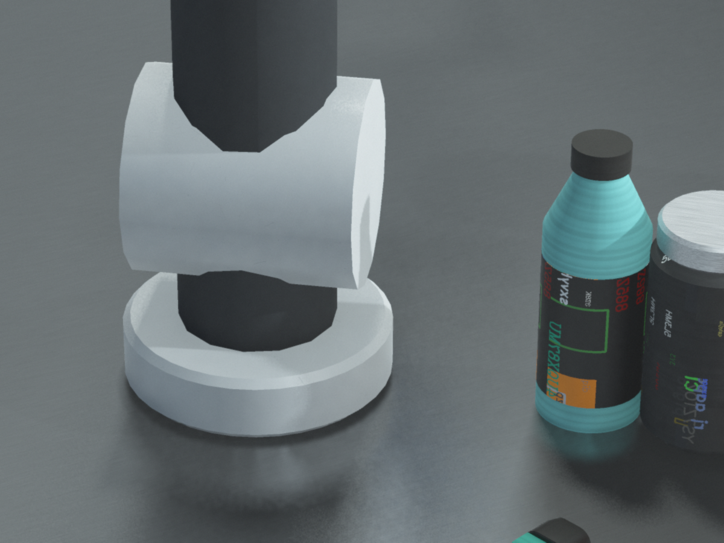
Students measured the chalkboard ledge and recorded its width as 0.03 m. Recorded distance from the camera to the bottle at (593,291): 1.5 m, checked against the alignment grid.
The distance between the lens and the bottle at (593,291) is 1.5 m.
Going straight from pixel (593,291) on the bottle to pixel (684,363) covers 0.06 m.
